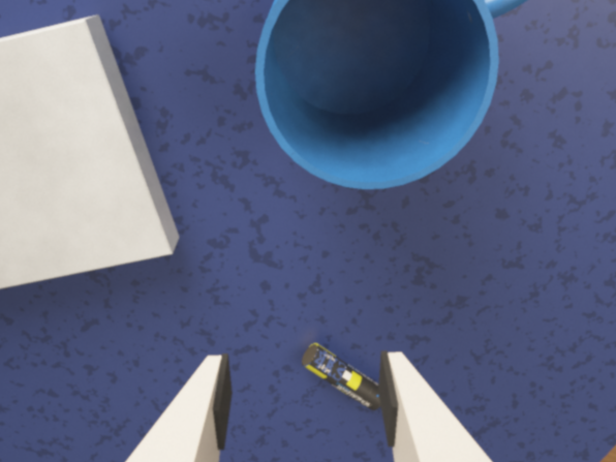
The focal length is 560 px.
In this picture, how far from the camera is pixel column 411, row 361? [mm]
Estimated at 405 mm.
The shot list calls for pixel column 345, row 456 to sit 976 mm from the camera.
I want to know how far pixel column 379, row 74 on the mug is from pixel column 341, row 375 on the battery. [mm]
Close to 203 mm.
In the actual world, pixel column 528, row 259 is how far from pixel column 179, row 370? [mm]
I'd say 254 mm.
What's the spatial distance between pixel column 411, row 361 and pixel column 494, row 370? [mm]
Straight line: 62 mm.
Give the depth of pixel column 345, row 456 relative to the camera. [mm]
Pixel column 345, row 456 sits about 447 mm away.
